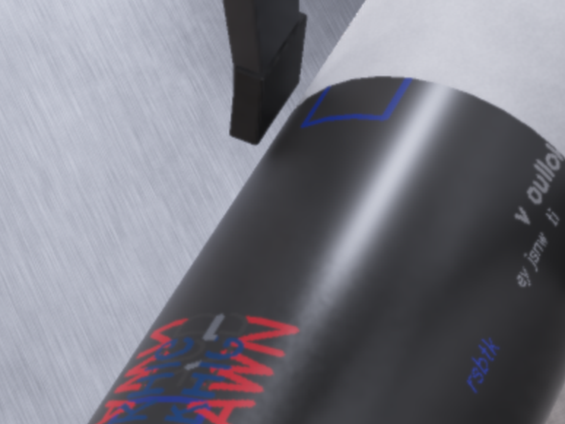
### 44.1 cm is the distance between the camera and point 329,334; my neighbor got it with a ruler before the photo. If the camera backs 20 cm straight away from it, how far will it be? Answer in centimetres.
64.1 cm

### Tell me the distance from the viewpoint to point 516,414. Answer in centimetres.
About 46.2 cm

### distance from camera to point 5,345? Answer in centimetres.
About 75.4 cm

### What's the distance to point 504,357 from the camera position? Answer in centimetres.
About 45.9 cm

